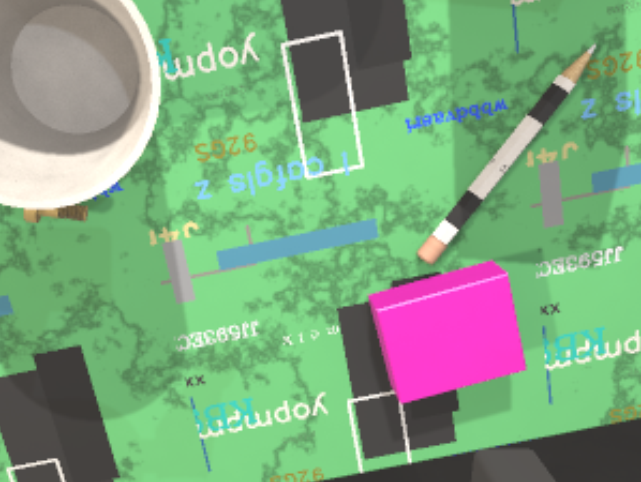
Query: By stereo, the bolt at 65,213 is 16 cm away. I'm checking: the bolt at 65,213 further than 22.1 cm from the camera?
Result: no
